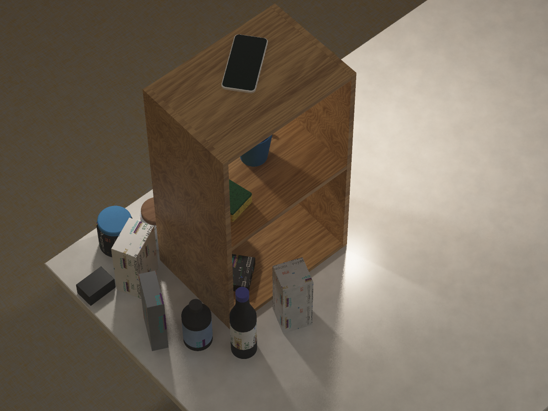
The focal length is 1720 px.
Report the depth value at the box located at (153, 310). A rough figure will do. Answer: The distance from the camera to the box located at (153, 310) is 3.8 meters.
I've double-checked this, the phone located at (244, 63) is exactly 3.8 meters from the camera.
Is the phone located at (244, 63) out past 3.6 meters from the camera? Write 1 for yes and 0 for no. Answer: 1
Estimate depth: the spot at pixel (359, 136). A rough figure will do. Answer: Along the camera's viewing axis, the spot at pixel (359, 136) is 4.5 meters out.
